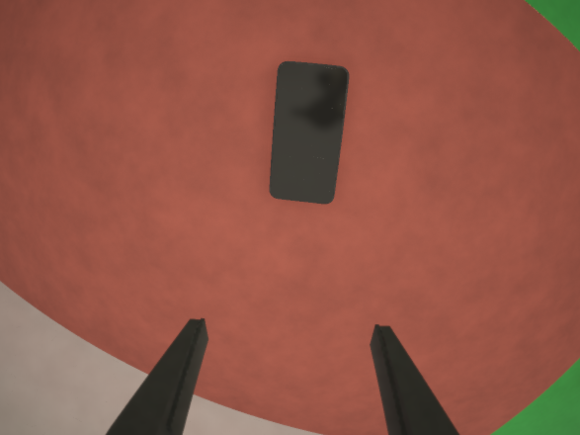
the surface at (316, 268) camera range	39 centimetres
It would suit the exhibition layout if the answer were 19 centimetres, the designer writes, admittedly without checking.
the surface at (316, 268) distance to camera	39 centimetres
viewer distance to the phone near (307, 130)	31 centimetres
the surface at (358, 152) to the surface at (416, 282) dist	19 centimetres
